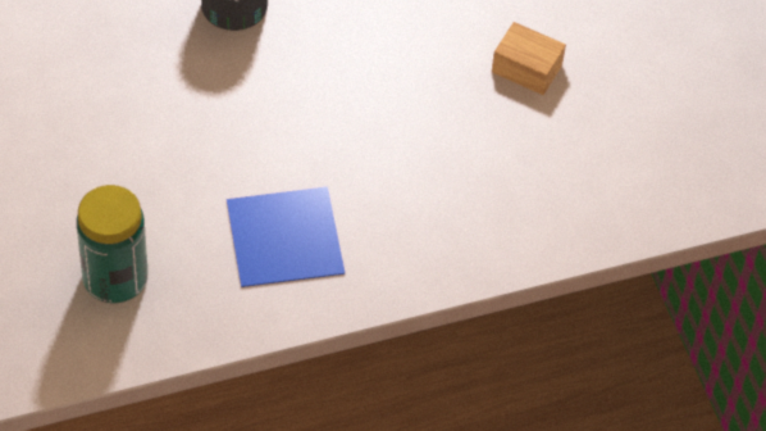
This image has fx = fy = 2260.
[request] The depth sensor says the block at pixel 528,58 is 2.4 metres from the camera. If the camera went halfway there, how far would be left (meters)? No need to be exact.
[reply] 1.2
